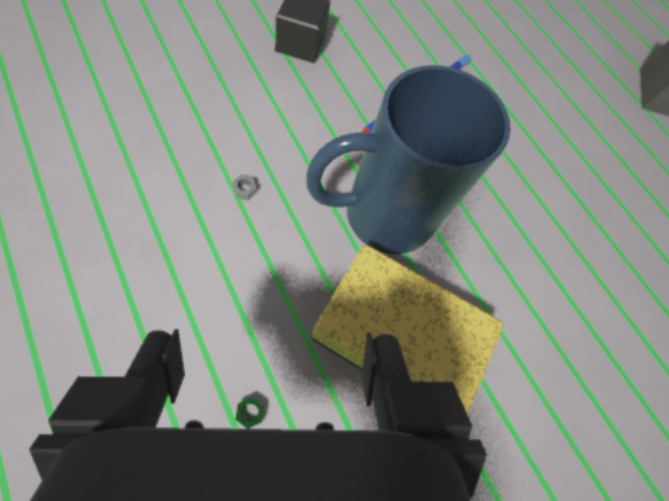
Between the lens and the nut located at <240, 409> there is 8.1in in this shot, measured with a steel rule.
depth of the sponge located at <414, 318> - 8.5in
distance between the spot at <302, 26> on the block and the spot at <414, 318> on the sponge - 8.3in
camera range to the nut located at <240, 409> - 8.1in
